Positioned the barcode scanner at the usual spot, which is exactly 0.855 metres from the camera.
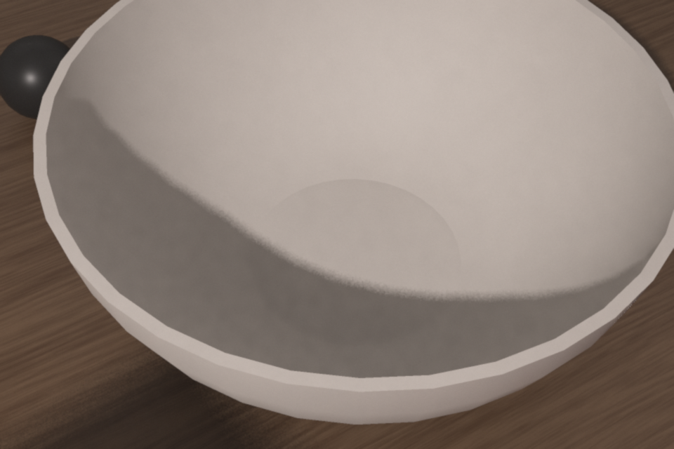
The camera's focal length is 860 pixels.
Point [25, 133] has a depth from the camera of 0.303 metres.
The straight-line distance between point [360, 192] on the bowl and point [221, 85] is 0.057 metres.
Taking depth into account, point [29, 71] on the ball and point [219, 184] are 0.076 metres apart.
